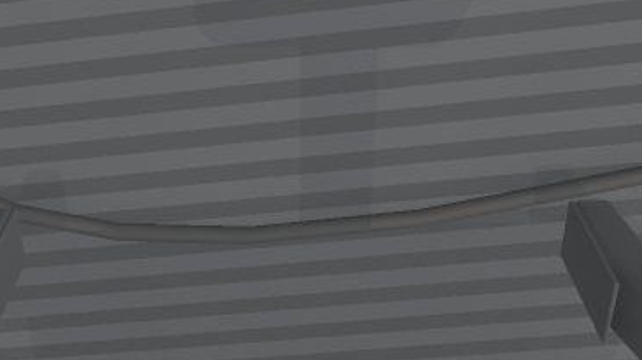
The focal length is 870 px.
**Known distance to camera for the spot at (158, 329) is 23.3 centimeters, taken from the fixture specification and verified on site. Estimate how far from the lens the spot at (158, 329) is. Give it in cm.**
23.3 cm.

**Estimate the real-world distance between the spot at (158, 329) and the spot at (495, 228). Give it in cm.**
I get 9.3 cm.

